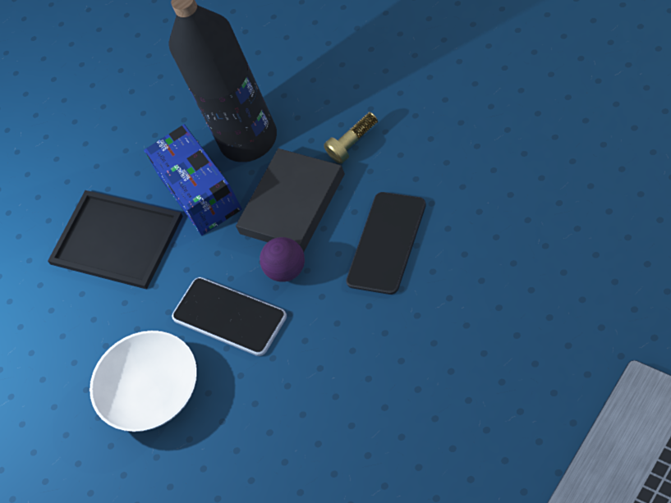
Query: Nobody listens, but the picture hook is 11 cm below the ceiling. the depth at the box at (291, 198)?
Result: 226 cm.
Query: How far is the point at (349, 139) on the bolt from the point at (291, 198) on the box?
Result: 12 cm.
